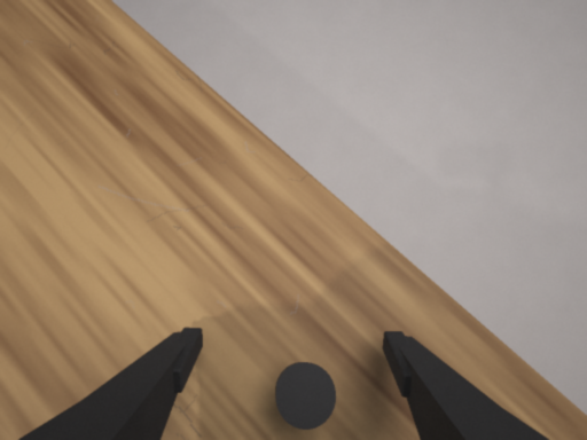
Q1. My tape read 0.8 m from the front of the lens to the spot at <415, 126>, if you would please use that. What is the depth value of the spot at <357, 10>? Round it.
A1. 0.92 m.

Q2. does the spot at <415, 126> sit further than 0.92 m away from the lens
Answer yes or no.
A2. No.

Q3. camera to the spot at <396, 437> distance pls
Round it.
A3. 0.1 m.

